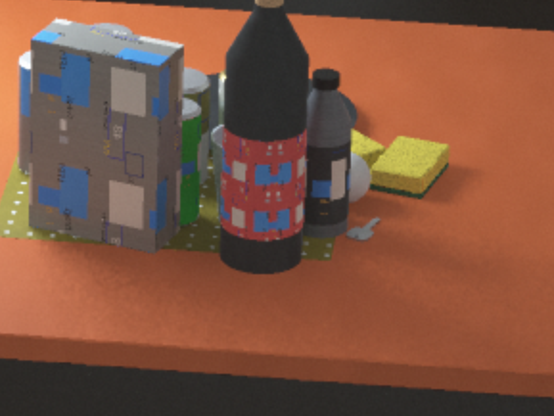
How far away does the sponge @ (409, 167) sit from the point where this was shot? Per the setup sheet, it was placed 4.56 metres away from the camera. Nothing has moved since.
4.56 metres
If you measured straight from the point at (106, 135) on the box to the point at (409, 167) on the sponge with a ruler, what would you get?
0.32 metres
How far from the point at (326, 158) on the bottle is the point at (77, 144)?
0.23 metres
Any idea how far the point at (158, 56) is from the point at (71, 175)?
0.15 metres
